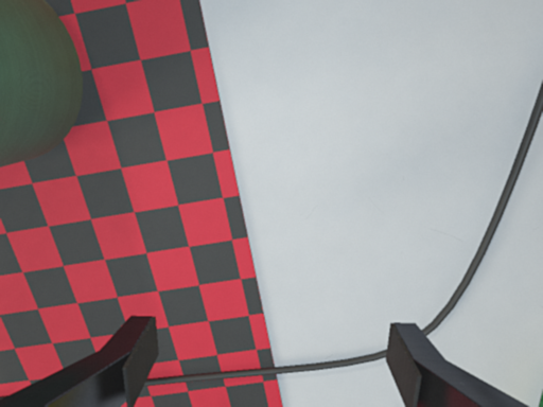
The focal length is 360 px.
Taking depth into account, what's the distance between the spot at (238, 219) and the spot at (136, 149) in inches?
2 inches.
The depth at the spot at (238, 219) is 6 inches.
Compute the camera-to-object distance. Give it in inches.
6 inches.
